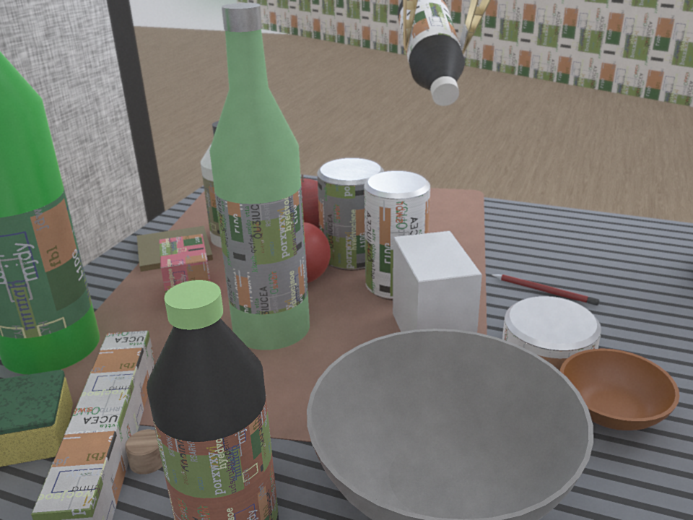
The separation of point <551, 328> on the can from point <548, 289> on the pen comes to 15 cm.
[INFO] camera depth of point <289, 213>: 72 cm
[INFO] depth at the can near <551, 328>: 73 cm
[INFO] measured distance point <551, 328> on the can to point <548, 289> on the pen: 15 cm
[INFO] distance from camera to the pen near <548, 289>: 87 cm
